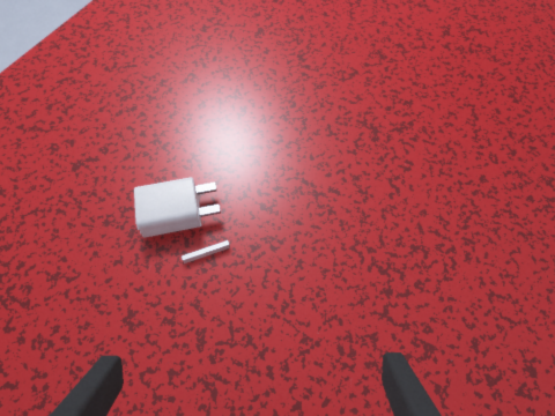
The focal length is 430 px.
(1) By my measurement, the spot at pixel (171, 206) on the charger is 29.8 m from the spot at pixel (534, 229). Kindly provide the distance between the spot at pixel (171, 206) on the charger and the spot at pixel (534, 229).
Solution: That 29.8 m doesn't fit this picture. I'd estimate 29.8 cm.
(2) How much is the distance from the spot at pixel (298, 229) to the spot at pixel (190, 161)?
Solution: 12 cm
